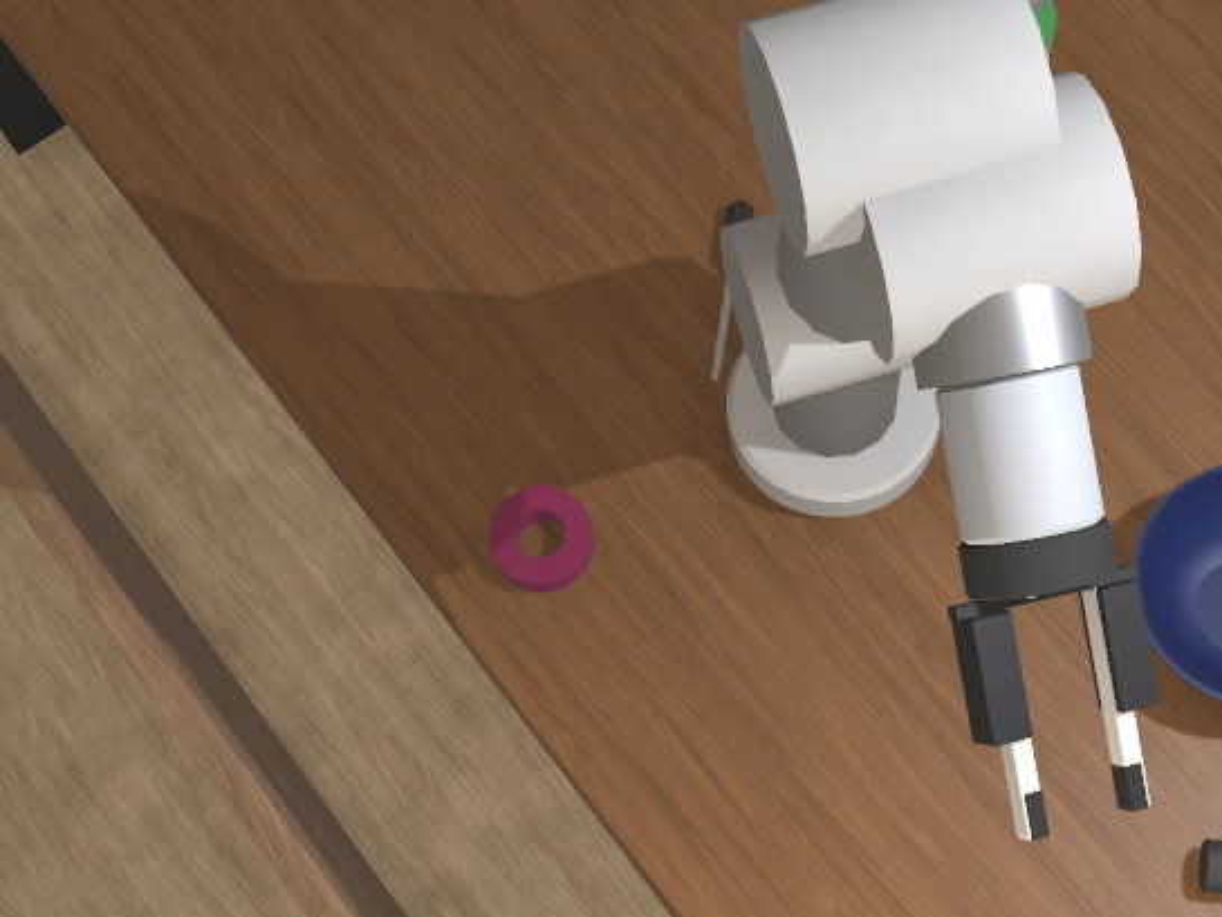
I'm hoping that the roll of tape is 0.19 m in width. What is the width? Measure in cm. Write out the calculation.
Depth ~ 137.2 cm
Edges: (489, 539), (593, 539)
Size in pixels = 593 - 489 = 104 px
Focal length ~ 2200 px
Physical size = depth * size in pixels / focal length = 137.2 * 104 / 2200 = 6.5 cm
